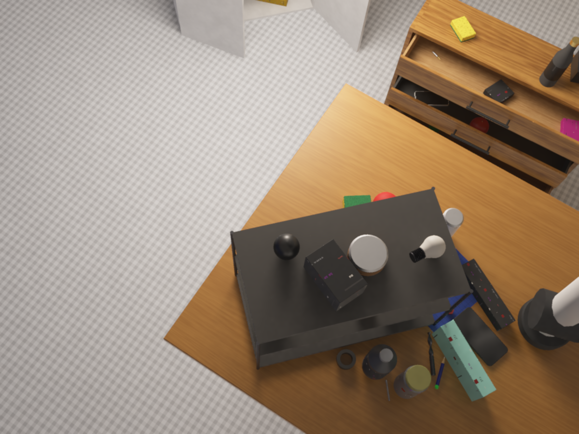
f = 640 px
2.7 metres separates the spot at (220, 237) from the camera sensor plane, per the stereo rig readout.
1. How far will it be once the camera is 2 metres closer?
0.7 metres.
